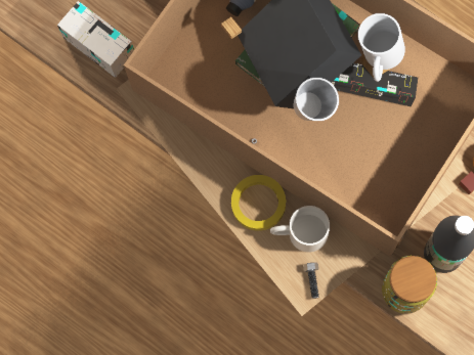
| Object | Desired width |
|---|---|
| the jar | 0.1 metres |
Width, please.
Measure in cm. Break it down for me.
Depth ≈ 241.0 cm
Edge pixels: (389, 271), (429, 297)
Apparent span = √((429 − 389)² + (297 − 271)²) = 48 px
Focal length ≈ 1350 px
Actual span = depth × apparent span / focal length = 241.0 × 48 / 1350 = 8.6 cm
